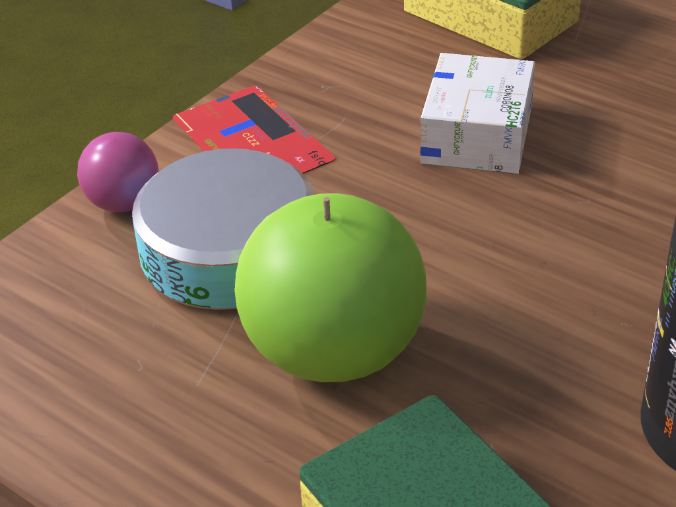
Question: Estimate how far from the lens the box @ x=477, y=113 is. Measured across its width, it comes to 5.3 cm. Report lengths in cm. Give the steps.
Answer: True size: about 5.3 cm, as given
Edges: (424, 106), (529, 117)
Size in the image = sqrt((529 - 424)^2 + (117 - 106)^2) = 106 px
Focal length: about 1270 px
Depth = focal length * true size / size in the image = 1270 * 5.3 / 106 = 63.5 cm
